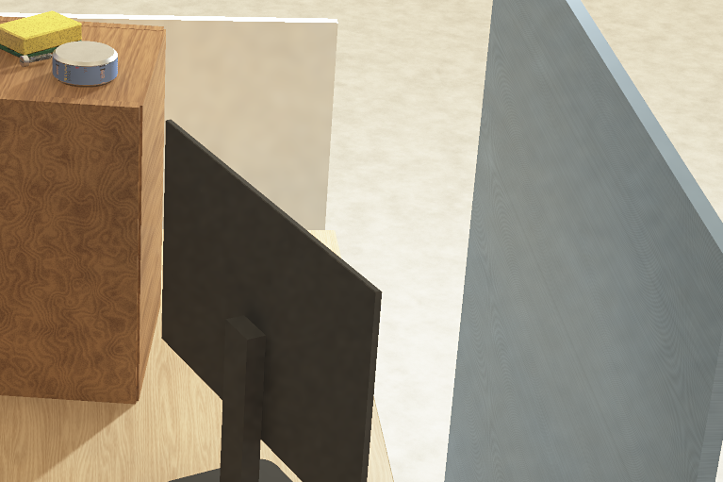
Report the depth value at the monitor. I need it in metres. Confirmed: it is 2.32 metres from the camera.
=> 2.32 metres.
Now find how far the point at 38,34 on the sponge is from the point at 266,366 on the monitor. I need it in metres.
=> About 0.61 metres.
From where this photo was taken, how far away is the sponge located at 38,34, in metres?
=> About 2.61 metres.
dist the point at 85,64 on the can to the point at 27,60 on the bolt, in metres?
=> About 0.1 metres.
